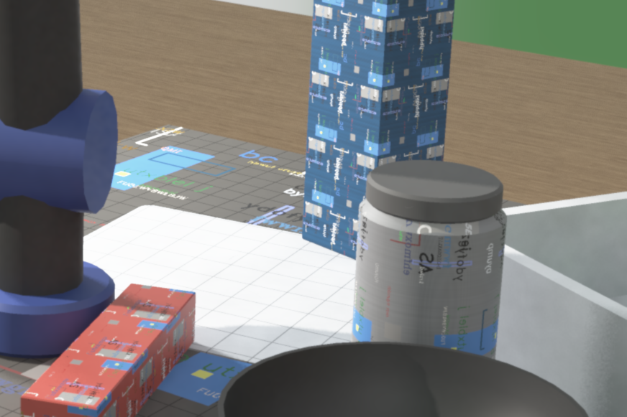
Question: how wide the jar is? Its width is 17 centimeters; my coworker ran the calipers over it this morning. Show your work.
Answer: Actual span = 17.0 cm, as given
So the width is 17.0 cm.
